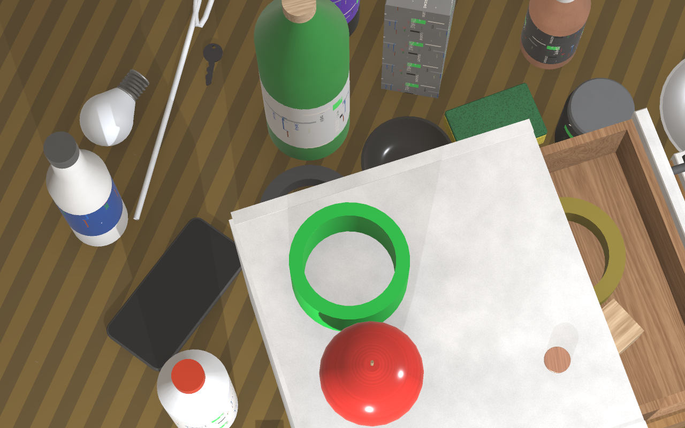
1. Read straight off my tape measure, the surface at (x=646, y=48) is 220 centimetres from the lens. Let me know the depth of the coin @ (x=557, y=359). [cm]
169 centimetres.
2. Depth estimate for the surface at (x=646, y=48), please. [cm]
220 centimetres.
